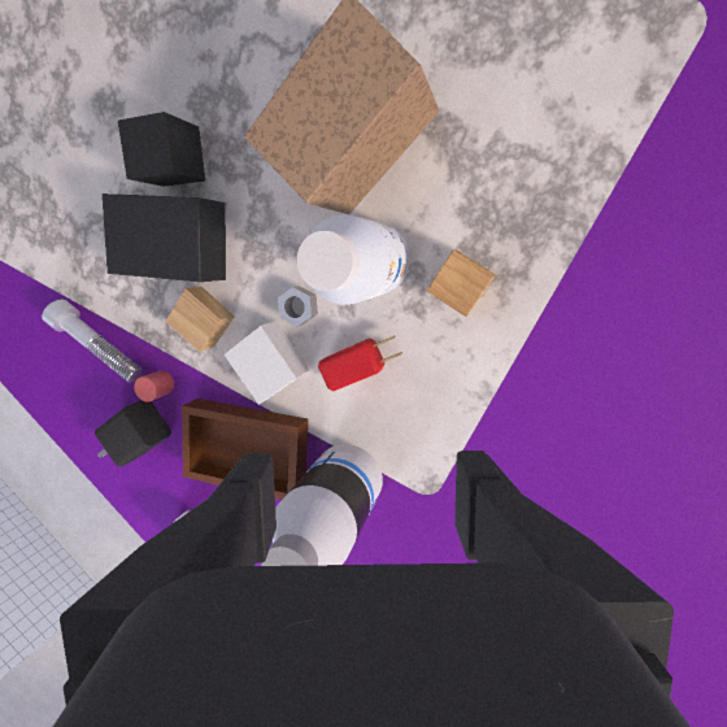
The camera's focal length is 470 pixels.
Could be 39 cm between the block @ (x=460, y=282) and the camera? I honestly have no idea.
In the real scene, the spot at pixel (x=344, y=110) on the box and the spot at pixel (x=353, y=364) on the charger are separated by 15.9 cm, point to point.
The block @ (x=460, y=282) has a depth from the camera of 29.4 cm.
